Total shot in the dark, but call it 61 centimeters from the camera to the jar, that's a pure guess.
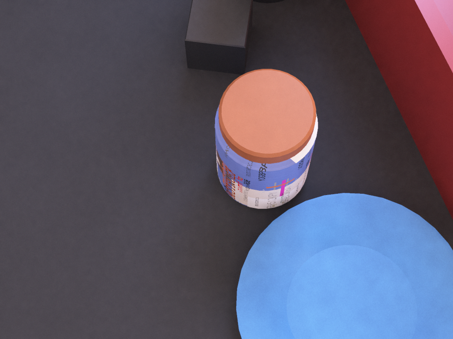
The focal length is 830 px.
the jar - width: 6.8 centimeters
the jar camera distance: 54.2 centimeters
